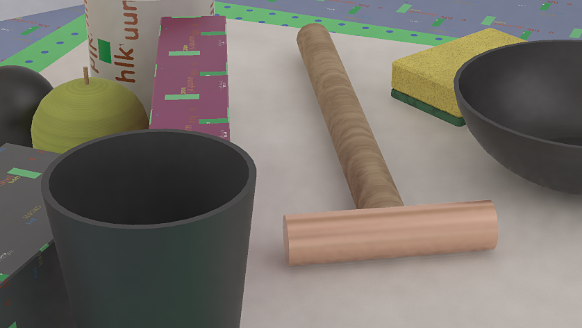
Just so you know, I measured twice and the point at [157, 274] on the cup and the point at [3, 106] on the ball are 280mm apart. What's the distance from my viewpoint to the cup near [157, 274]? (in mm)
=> That's 459mm.
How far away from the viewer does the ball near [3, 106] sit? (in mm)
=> 702mm.
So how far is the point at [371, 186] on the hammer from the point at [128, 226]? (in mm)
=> 229mm
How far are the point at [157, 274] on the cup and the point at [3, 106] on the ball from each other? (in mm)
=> Straight line: 280mm.
